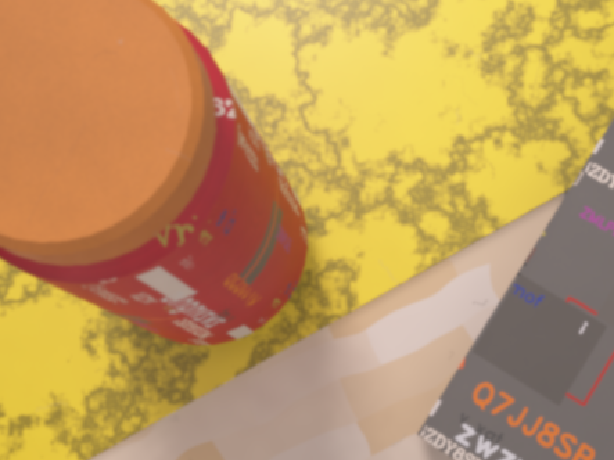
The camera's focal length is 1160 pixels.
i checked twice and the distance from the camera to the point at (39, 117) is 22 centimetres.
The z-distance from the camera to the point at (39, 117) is 22 centimetres.
